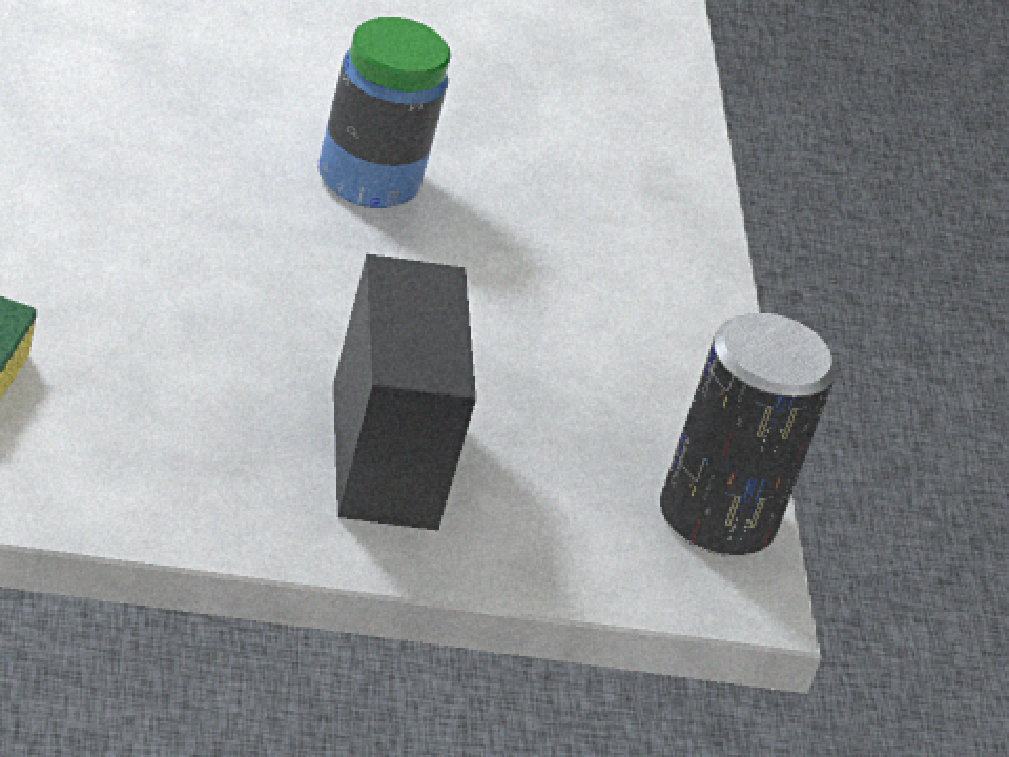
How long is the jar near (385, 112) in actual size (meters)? 0.11
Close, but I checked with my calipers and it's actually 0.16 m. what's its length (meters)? 0.16
